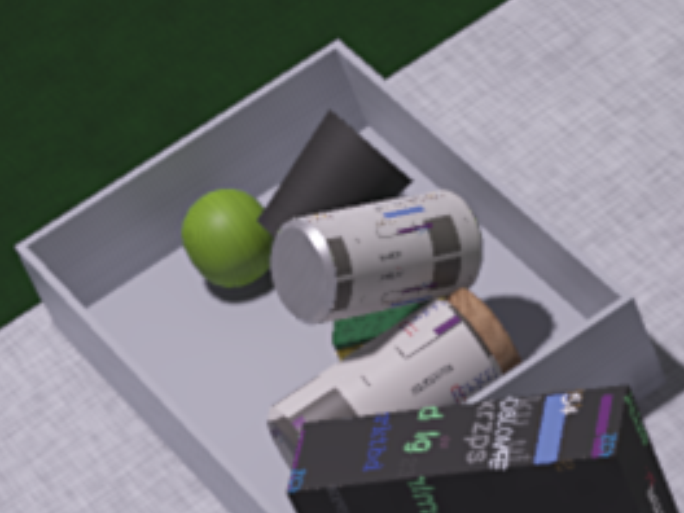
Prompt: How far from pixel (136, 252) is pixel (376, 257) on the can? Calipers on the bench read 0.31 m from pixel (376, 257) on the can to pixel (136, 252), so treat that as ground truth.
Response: 0.31 m

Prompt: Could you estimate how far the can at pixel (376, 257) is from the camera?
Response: Around 2.76 m

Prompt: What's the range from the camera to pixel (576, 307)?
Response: Around 2.86 m

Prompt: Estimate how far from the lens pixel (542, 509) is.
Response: Around 2.58 m

